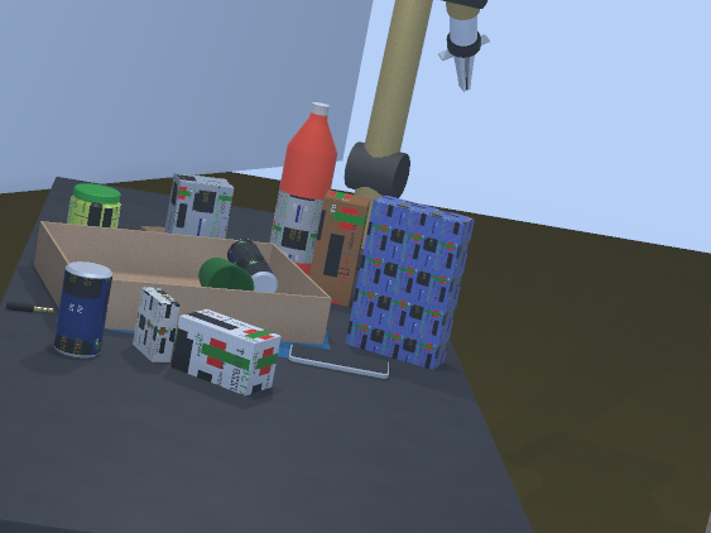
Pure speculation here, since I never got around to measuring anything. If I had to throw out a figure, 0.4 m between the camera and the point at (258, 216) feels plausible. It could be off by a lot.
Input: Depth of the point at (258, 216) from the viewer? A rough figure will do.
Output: Depth: 3.4 m.
